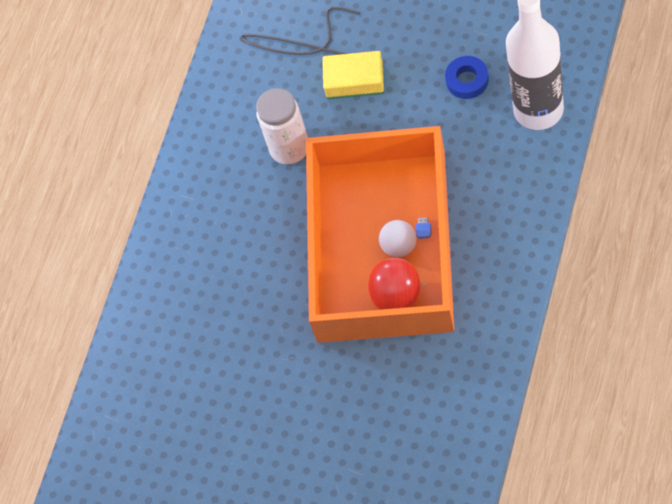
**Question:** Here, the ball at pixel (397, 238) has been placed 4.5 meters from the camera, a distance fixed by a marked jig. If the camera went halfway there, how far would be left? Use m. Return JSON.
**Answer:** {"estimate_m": 2.25}

